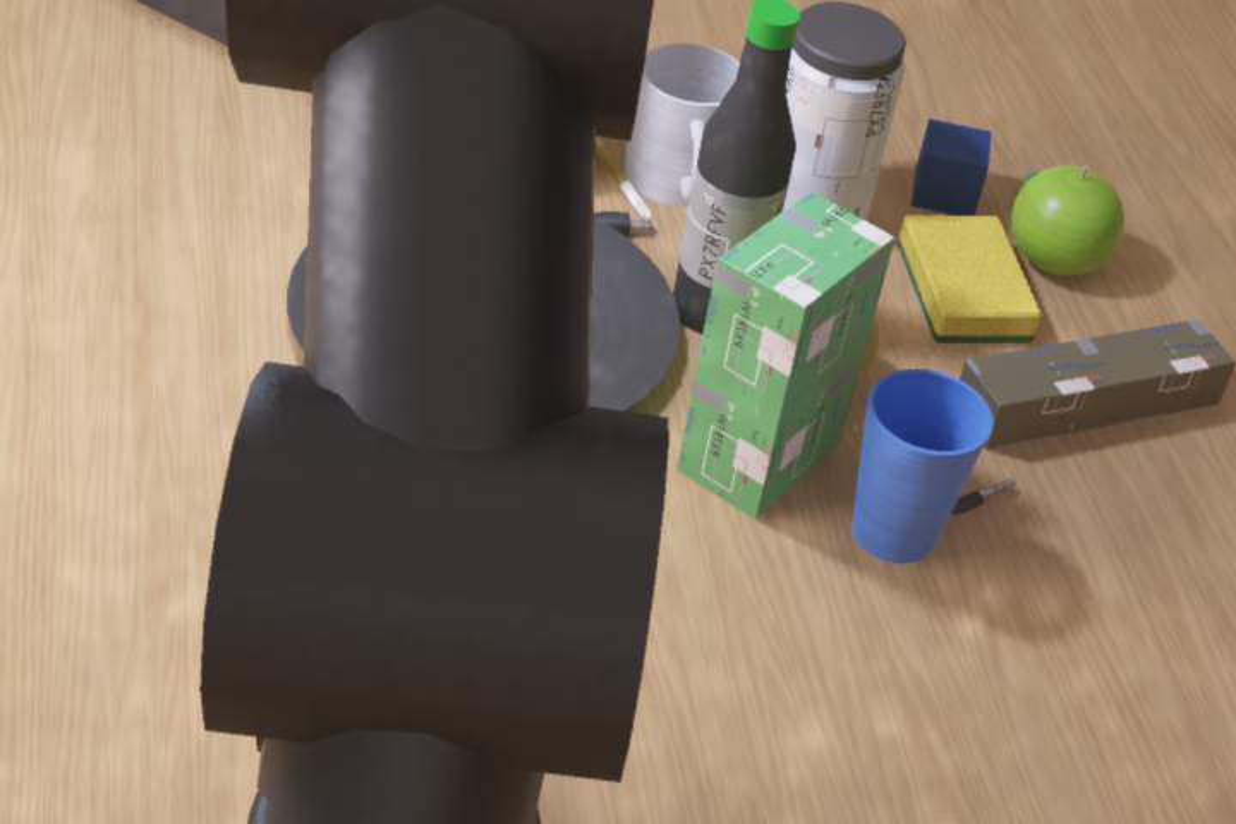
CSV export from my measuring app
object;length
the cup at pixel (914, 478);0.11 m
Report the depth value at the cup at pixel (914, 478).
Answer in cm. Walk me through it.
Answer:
True size ≈ 11.0 cm (as stated)
Edge pixels: (911, 562), (934, 372)
Size in pixels = sqrt((934 - 911)^2 + (562 - 372)^2) = 191 px
Focal length ≈ 2100 px
Depth = focal length * true size / size in pixels = 2100 * 11.0 / 191 = 120.9 cm
